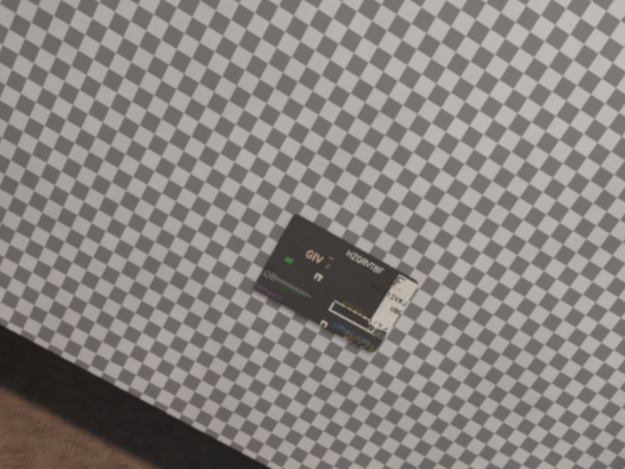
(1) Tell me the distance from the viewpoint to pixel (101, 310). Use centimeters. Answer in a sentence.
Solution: Along the camera's viewing axis, pixel (101, 310) is 32 centimetres out.
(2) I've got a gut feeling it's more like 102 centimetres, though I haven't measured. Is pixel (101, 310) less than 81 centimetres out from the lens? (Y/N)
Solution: Y
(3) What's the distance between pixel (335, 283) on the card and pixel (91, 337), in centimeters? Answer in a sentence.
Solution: Pixel (335, 283) on the card and pixel (91, 337) are 16 centimetres apart.
